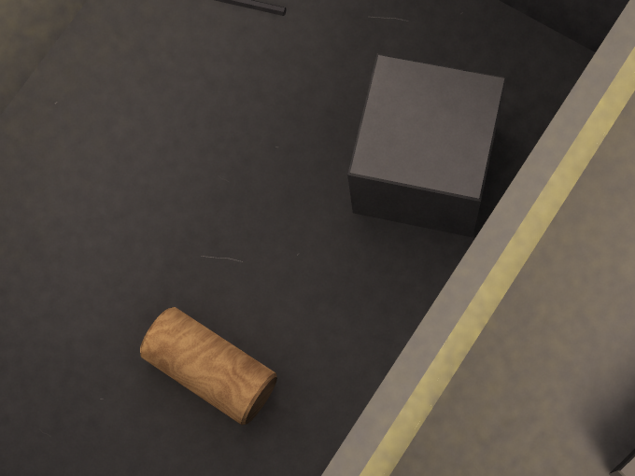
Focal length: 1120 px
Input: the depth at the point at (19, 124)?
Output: That's 21.5 inches.
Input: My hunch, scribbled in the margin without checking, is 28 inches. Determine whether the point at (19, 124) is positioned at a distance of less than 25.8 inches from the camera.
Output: Yes
